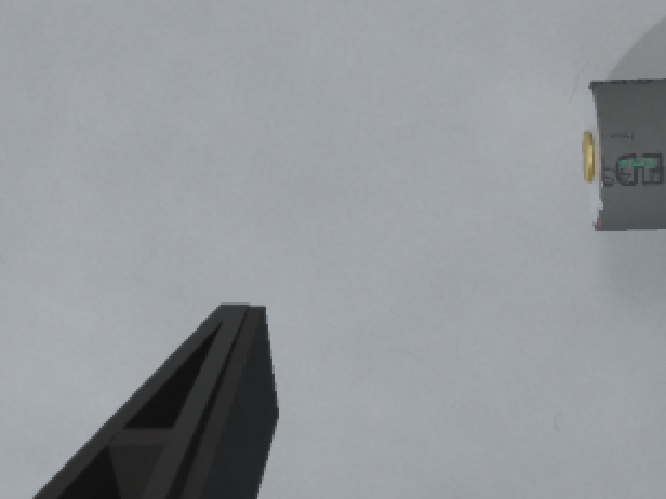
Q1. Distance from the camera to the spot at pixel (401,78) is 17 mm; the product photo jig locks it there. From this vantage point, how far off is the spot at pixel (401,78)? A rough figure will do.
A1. About 17 cm, going by the photo. Is 17 mm a typo?

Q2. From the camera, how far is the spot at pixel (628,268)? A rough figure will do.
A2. Somewhere near 18 cm.

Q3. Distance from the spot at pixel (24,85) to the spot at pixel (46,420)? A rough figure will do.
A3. Around 8 cm.

